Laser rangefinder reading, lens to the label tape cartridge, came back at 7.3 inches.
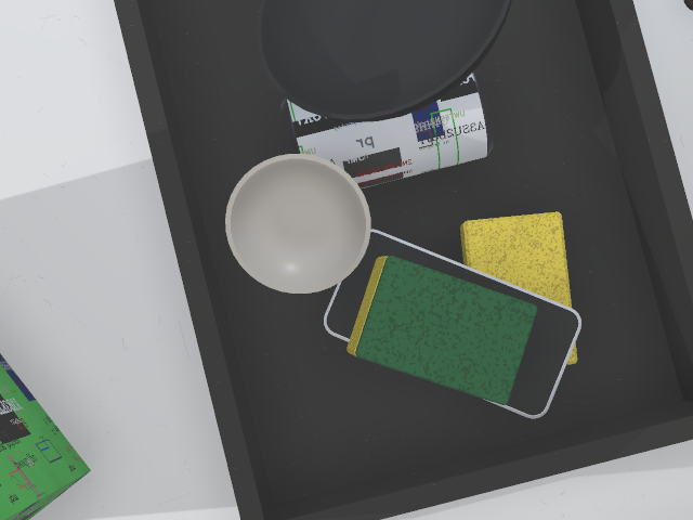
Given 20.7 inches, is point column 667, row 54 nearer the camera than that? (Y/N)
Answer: N
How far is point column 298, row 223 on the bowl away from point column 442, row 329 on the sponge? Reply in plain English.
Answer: Roughly 4.4 inches in a straight line.
